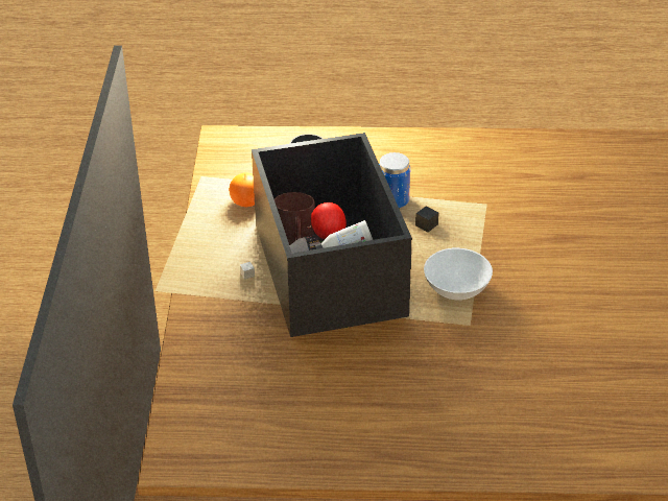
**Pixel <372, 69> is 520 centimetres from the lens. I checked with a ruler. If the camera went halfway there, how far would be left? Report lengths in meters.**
Going by the figure you gave, it's 2.6 metres.

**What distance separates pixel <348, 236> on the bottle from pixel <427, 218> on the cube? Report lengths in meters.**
Straight line: 0.35 metres.

